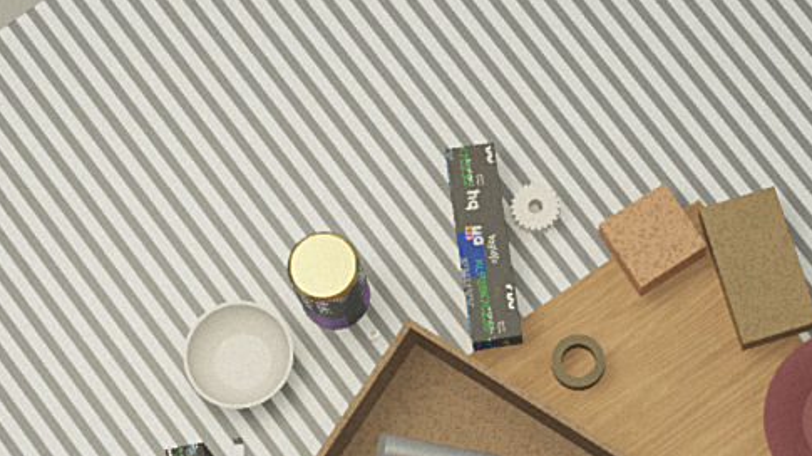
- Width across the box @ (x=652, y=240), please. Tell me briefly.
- Somewhere near 0.08 m.
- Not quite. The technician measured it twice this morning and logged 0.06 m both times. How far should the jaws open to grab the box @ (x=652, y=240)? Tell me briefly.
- 0.06 m wide.
